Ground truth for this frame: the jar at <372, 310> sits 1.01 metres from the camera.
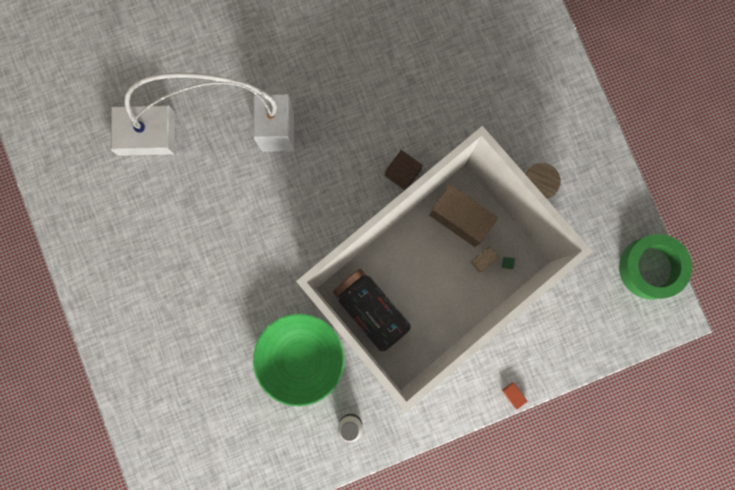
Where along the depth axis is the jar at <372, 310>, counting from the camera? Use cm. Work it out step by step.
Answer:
Distance from the camera = 101.0 cm, as given
No estimate is needed, so the answer is 101.0 cm.
